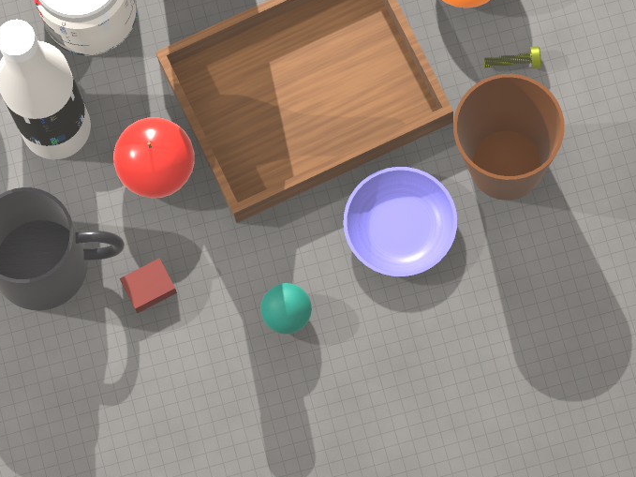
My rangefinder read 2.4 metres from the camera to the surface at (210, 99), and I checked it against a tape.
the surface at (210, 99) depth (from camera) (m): 2.4
